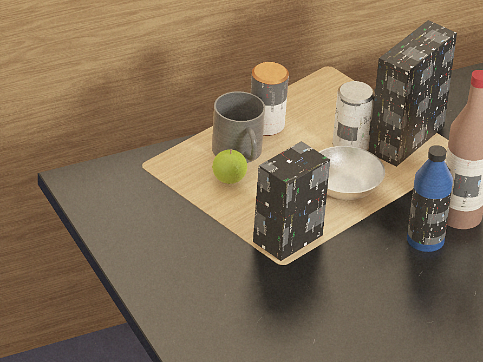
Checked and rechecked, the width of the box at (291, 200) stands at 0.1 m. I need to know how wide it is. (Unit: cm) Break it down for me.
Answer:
True size ≈ 10.0 cm (your figure)
There's nothing to calculate: the width is 10.0 cm.
